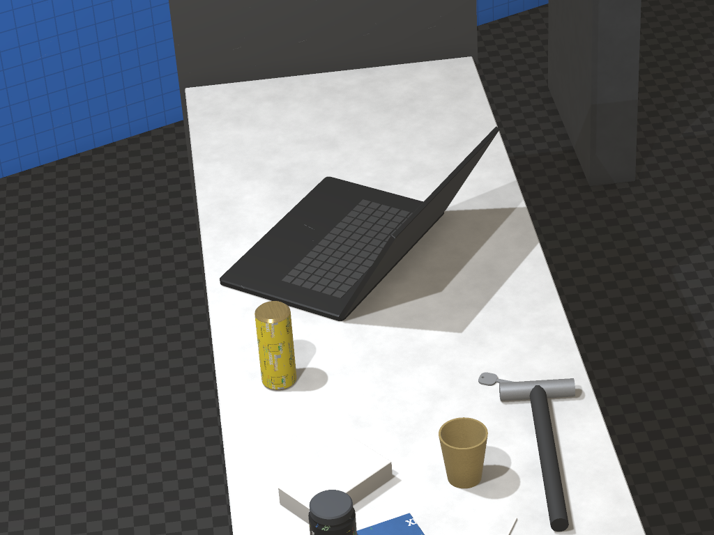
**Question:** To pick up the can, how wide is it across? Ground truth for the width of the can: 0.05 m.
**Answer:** 0.05 m

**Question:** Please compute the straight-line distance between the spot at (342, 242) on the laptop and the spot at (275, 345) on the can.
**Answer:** roughly 0.37 m

